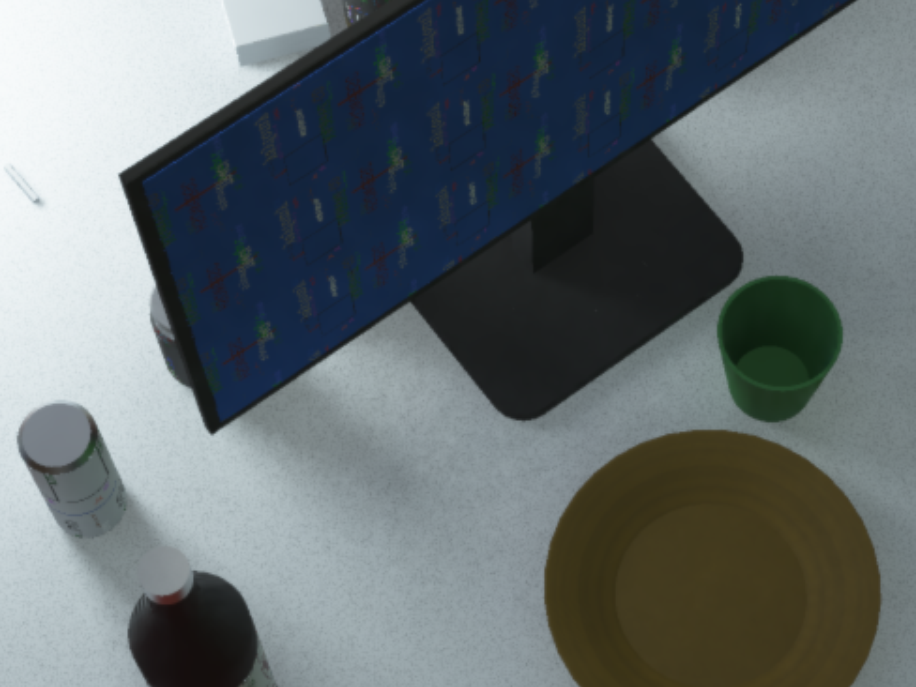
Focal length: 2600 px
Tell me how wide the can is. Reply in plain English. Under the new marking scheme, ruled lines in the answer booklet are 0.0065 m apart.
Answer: I'd estimate 0.05 m.
